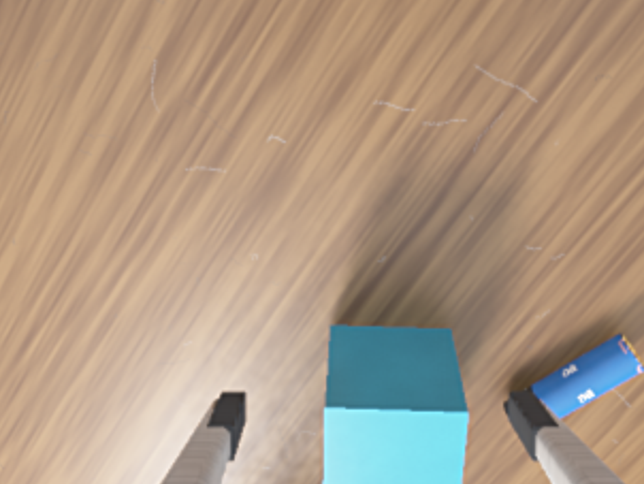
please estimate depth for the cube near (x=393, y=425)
23 centimeters
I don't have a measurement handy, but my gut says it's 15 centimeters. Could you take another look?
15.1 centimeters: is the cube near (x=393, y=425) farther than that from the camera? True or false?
true
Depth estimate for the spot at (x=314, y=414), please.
28.6 centimeters
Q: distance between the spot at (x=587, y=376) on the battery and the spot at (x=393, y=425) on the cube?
7.6 centimeters
